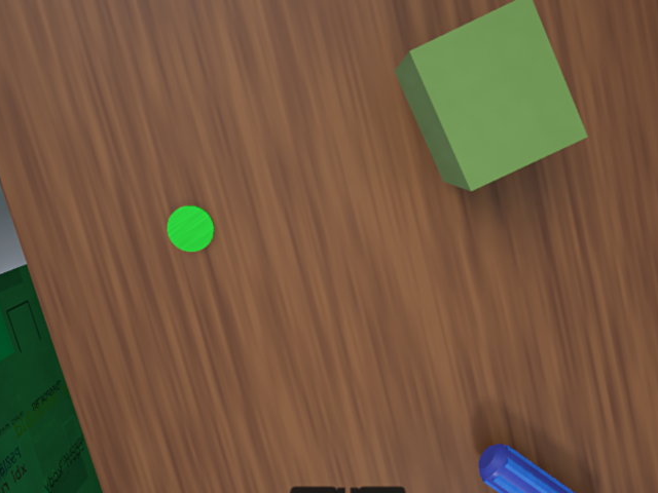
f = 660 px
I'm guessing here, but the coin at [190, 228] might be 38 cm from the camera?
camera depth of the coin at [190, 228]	29 cm.
